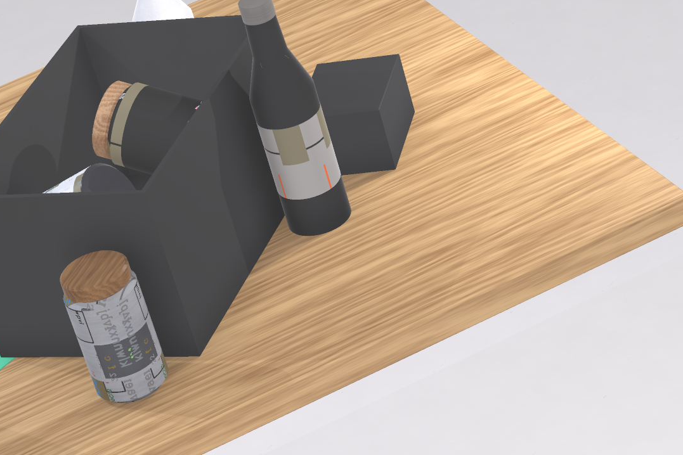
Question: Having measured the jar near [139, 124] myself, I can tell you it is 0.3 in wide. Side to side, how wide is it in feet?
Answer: I think there's been a mix-up: it looks like 0.3 ft, not 0.3 in.

